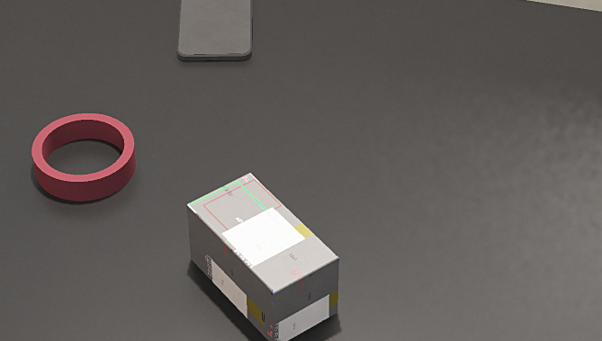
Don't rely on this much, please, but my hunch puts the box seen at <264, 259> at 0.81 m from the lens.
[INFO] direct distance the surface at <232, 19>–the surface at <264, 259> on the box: 0.4 m
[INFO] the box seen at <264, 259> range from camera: 1.22 m
